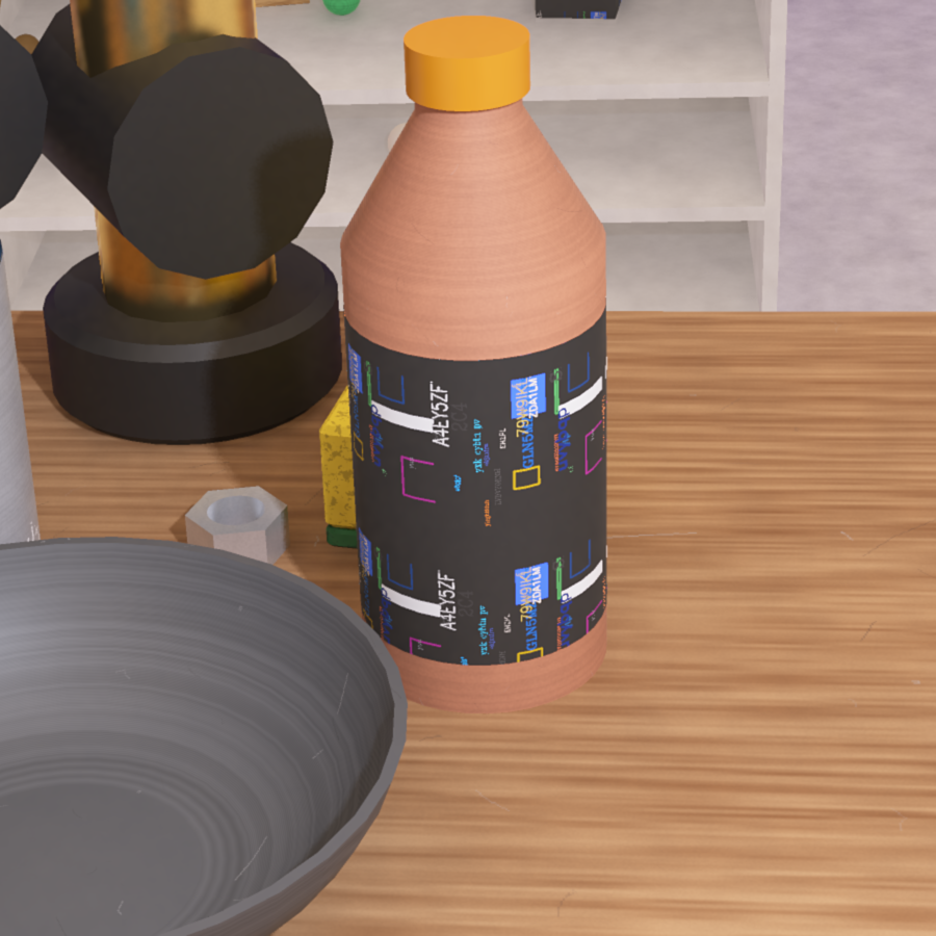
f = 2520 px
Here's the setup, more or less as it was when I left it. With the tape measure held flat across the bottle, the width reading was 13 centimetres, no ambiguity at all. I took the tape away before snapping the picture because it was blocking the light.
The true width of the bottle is 13 centimetres.
